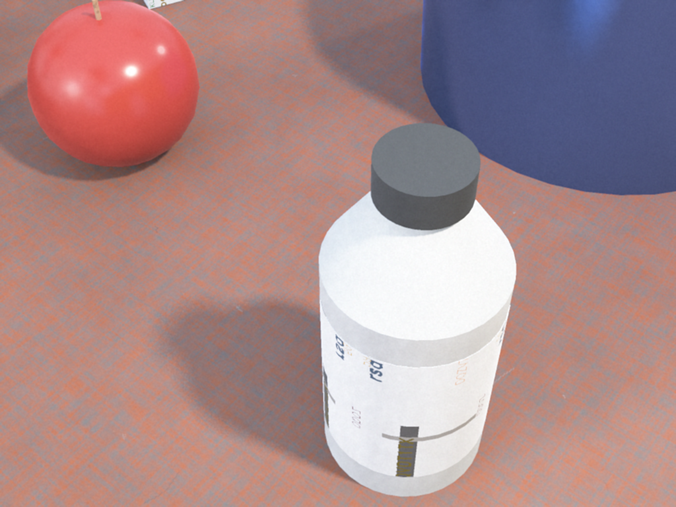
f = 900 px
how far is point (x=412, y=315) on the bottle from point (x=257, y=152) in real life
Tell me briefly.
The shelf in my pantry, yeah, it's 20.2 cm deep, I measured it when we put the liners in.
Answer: That's roughly 22.2 cm.
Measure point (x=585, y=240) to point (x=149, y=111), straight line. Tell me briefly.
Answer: roughly 20.8 cm
